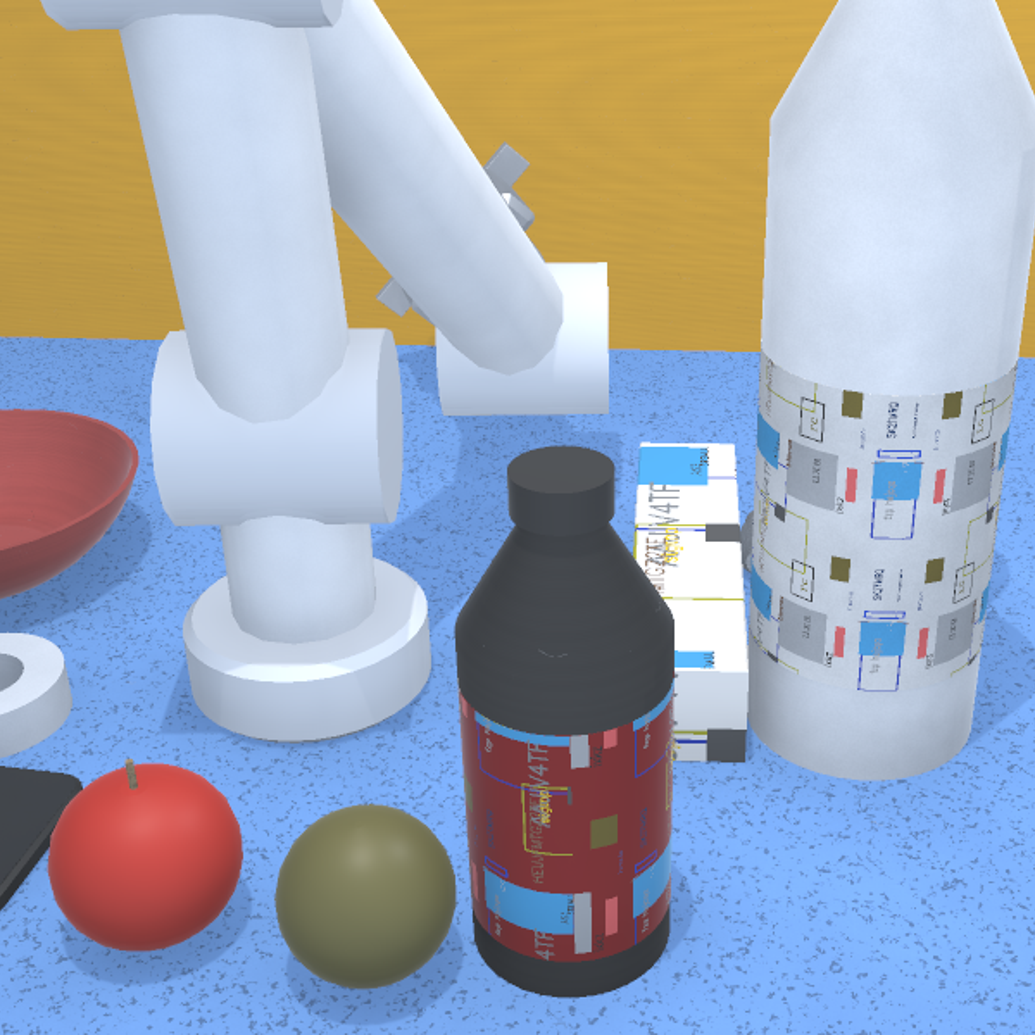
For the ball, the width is 5.3 centimeters.
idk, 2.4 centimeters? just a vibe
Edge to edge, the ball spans 5.3 centimeters.
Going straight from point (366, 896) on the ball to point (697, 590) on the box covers 20.8 centimeters.
